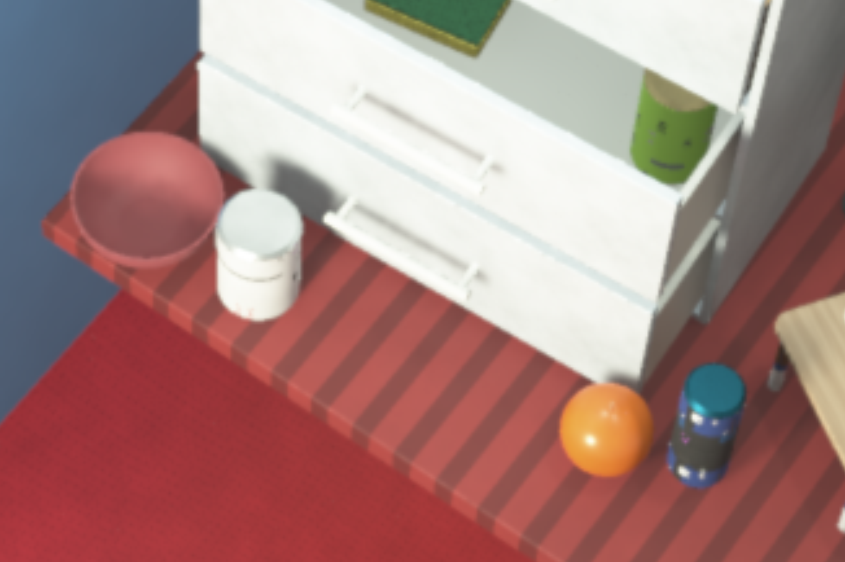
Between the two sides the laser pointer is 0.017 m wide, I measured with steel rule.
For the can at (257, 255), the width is 0.07 m.
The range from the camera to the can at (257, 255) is 2.74 m.
